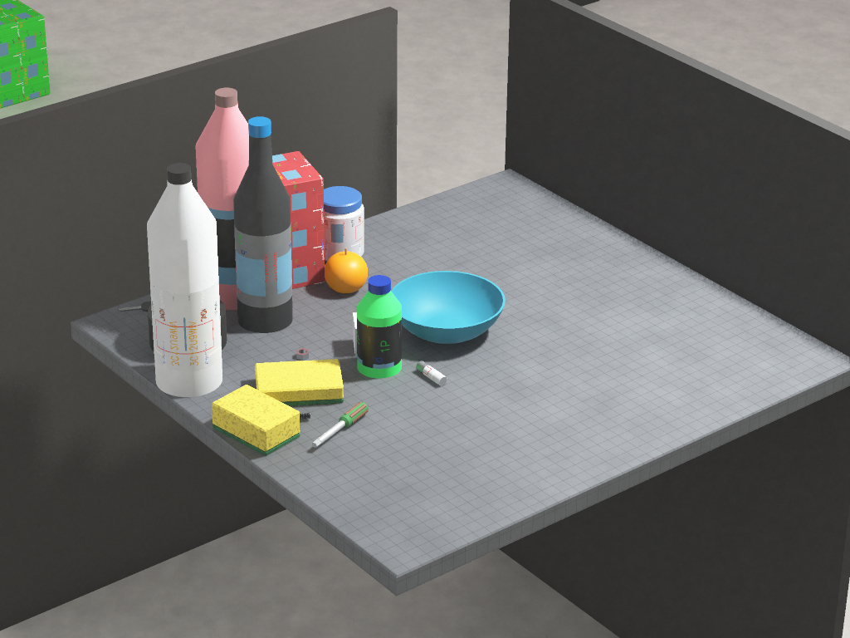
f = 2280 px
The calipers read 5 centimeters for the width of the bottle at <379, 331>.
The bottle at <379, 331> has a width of 5 centimeters.
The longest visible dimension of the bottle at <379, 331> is 12 centimeters.
